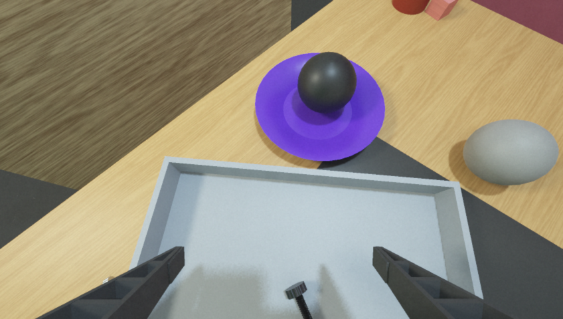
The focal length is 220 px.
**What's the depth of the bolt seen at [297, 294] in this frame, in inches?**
7.4

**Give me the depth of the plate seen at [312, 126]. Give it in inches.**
10.6

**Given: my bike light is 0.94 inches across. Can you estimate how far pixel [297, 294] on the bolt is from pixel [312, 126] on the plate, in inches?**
7

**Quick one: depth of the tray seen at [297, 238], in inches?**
8.8

